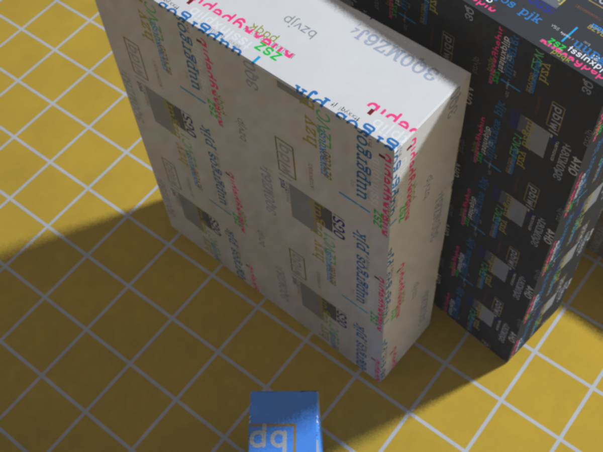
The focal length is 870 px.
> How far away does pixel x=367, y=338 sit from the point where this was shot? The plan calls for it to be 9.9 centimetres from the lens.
53.7 centimetres
